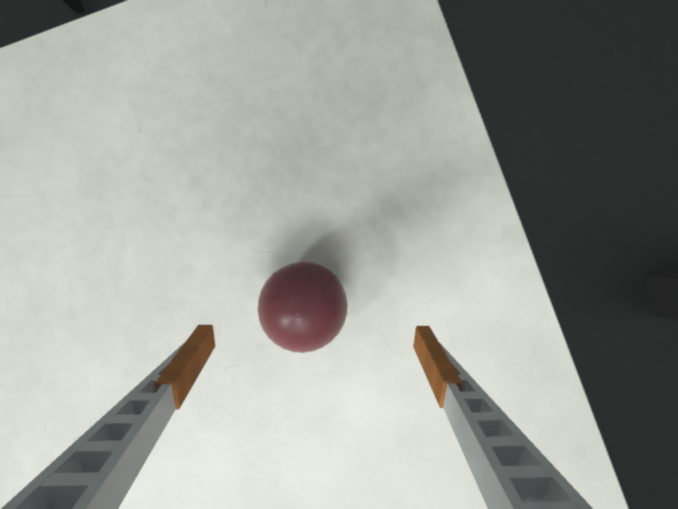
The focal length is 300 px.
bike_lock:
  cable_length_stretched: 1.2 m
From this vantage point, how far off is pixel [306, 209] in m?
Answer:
Roughly 0.247 m.
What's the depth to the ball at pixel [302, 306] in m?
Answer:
Roughly 0.184 m.
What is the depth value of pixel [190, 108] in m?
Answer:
Roughly 0.245 m.
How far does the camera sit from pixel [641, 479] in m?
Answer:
Roughly 1.141 m.
